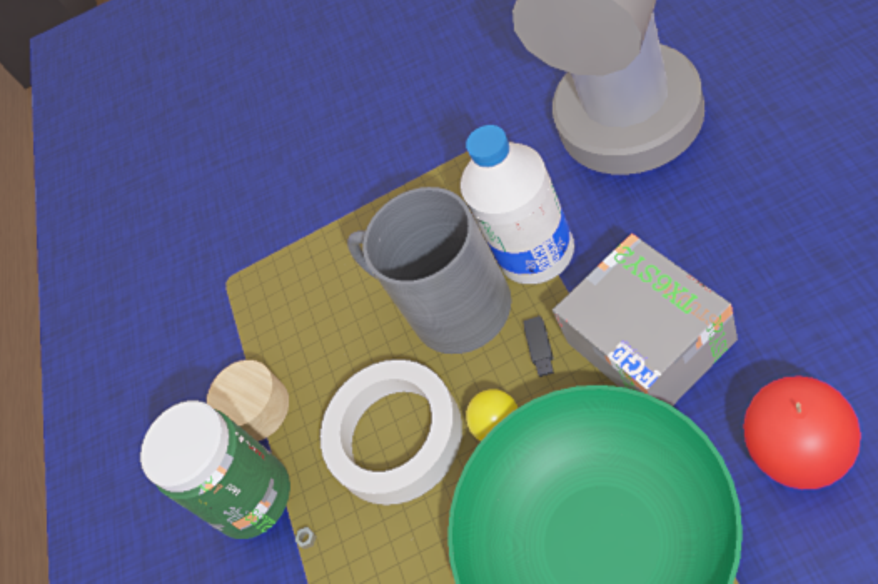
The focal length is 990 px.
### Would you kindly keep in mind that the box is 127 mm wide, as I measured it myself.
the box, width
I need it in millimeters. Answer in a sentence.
Width-wise, the box comes in at 127 mm.

